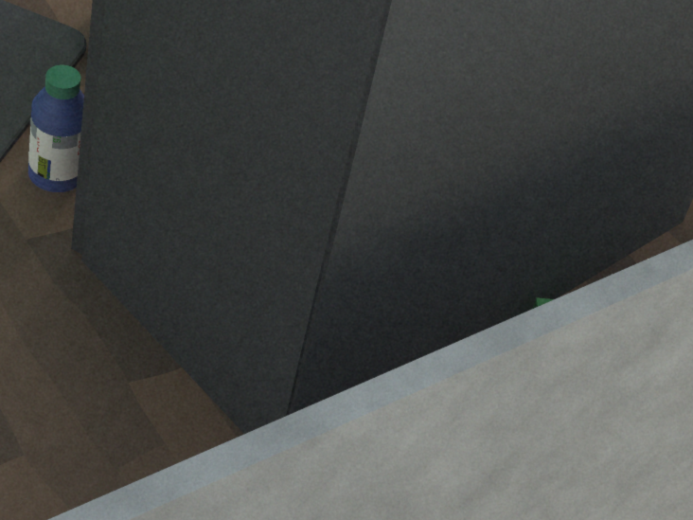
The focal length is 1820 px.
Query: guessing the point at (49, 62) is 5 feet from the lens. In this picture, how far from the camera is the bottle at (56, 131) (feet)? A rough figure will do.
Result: 5 feet.
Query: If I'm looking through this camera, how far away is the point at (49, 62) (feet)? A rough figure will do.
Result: 6 feet.
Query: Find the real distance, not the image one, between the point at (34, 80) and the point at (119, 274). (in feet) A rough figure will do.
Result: 1 foot.
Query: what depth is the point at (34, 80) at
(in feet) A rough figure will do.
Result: 6 feet.
